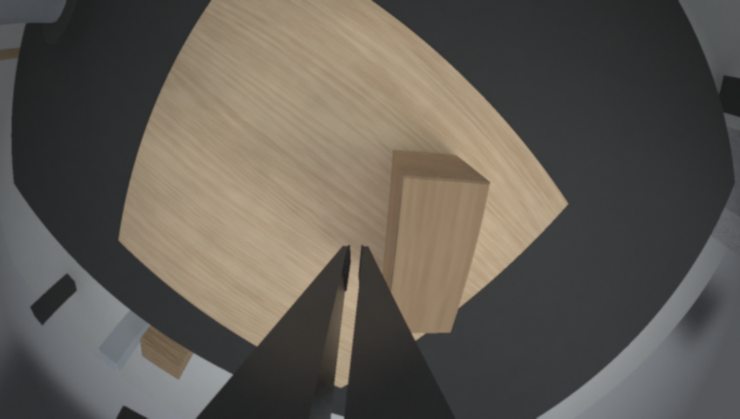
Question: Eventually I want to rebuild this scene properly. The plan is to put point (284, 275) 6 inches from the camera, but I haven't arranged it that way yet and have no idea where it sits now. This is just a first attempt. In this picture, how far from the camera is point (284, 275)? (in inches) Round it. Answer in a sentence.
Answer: Along the camera's viewing axis, point (284, 275) is 8 inches out.

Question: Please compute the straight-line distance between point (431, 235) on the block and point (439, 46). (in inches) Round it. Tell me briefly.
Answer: Straight-line distance, point (431, 235) on the block to point (439, 46): 5 inches.

